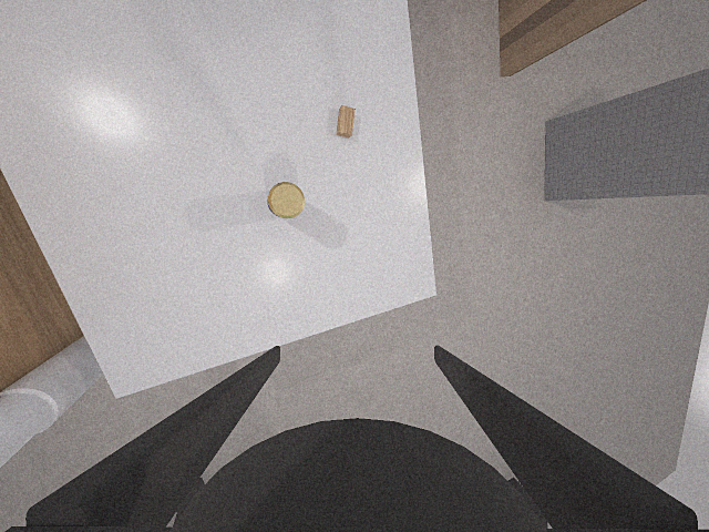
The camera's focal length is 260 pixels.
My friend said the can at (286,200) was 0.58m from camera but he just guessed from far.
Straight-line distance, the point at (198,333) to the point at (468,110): 1.76m.
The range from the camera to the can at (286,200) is 0.38m.
